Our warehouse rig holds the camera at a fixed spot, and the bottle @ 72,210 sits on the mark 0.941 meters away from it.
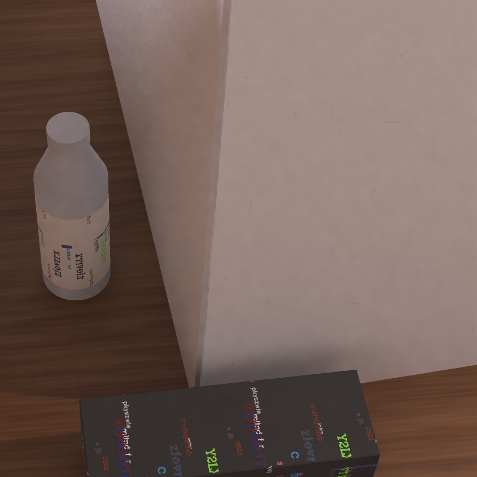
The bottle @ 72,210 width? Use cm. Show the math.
Depth ≈ 94.1 cm (as stated)
Edge pixels: (36, 207), (108, 204)
Size in the image = √((108 − 36)² + (207 − 204)²) = 72 px
Focal length ≈ 1240 px
True size = depth × size in the image / focal length = 94.1 × 72 / 1240 = 5.5 cm
